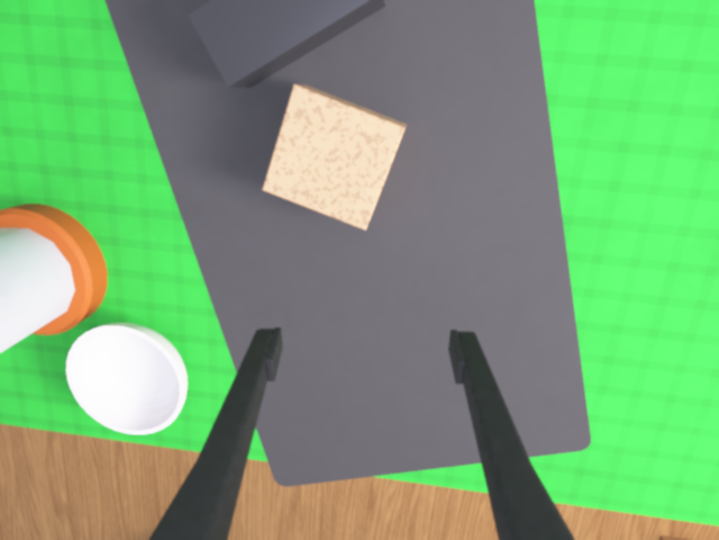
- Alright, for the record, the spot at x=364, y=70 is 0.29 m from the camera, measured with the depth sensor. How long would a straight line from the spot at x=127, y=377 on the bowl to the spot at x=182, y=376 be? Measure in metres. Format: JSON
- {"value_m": 0.062}
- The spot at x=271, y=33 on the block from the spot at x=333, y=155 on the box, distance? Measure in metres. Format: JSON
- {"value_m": 0.067}
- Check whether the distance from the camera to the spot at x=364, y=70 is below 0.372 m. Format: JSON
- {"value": true}
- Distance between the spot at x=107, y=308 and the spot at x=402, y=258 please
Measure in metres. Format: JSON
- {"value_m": 0.211}
